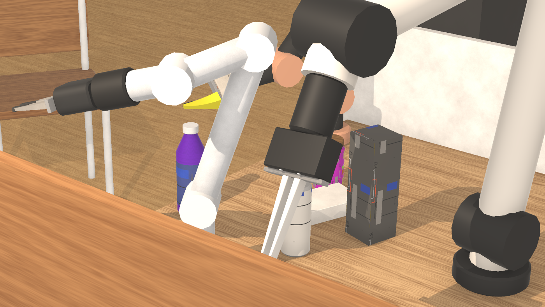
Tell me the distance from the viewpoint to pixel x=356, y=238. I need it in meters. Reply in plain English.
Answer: Somewhere near 1.83m.
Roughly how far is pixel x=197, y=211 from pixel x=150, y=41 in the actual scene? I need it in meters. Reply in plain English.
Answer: Roughly 4.39m in a straight line.
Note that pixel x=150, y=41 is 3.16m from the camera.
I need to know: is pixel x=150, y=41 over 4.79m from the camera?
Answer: No
